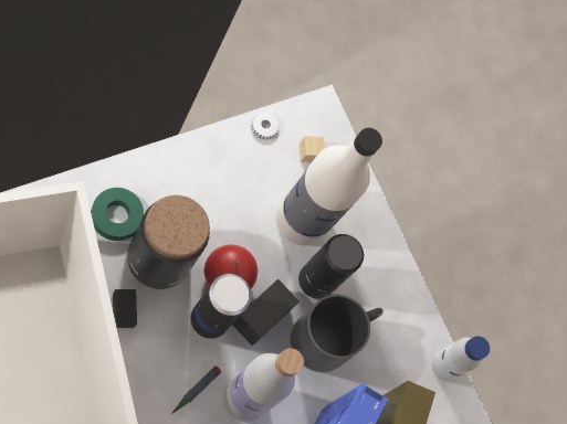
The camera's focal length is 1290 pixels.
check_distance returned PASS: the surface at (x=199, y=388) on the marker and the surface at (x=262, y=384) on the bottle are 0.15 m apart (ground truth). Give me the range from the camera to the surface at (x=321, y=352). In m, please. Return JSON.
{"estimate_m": 1.57}
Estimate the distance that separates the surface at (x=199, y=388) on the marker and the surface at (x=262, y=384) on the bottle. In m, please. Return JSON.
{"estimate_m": 0.15}
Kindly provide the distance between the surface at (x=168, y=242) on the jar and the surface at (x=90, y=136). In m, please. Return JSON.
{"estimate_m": 0.85}
